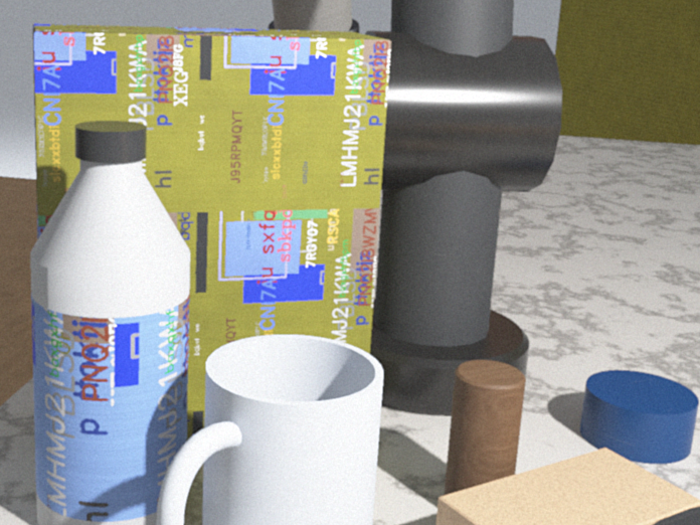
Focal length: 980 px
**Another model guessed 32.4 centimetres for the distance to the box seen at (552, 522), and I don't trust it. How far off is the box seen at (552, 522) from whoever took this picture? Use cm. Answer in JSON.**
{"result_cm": 41.7}

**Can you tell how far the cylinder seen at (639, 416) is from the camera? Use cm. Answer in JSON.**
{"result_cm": 53.7}

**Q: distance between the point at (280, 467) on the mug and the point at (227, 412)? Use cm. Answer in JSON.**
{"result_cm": 2.9}

